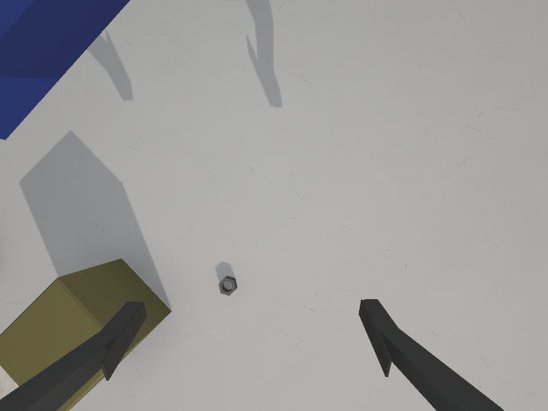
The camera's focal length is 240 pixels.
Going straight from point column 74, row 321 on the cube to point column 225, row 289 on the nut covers 96 mm.
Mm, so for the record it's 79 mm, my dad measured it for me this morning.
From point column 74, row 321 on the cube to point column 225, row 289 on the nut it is 79 mm.
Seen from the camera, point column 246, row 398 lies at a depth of 165 mm.
